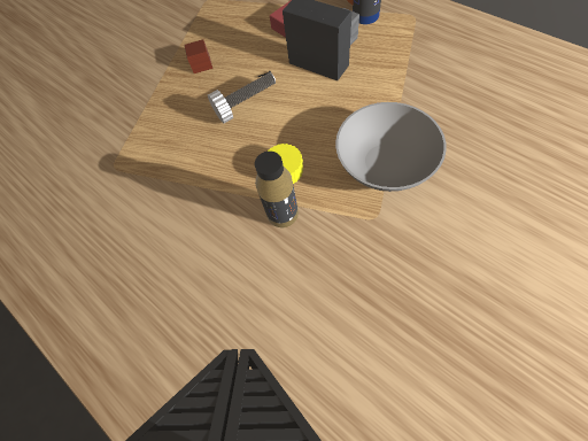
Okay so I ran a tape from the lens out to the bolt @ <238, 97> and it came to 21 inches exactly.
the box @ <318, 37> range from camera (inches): 20
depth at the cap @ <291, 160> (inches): 19
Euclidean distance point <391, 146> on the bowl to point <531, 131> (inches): 8
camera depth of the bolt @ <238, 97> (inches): 21
